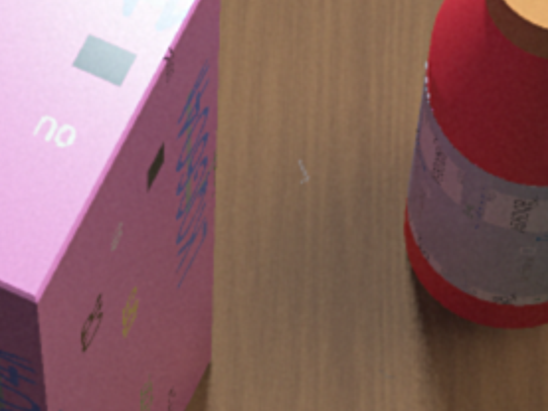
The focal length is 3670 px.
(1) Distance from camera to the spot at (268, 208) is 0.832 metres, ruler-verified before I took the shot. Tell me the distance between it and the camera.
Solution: 0.832 metres
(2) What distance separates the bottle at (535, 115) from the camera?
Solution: 0.726 metres
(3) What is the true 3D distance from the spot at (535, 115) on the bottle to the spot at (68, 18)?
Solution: 0.132 metres
